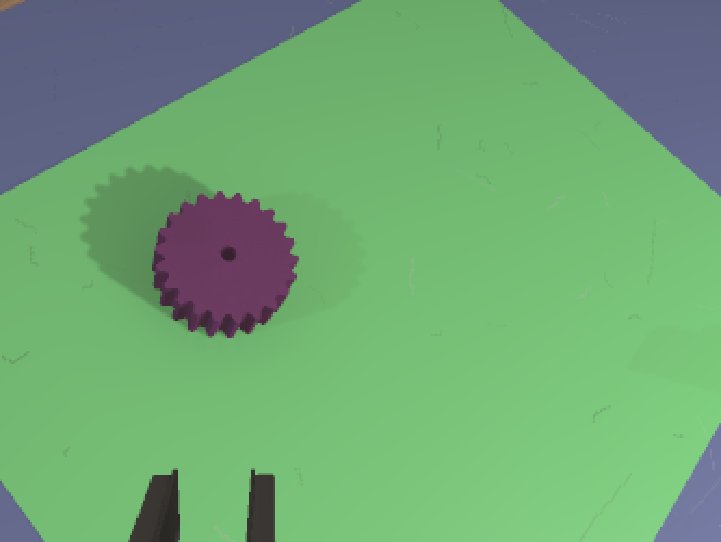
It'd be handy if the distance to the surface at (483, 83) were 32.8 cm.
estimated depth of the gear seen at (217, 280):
22.4 cm
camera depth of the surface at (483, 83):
33.4 cm
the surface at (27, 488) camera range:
19.4 cm
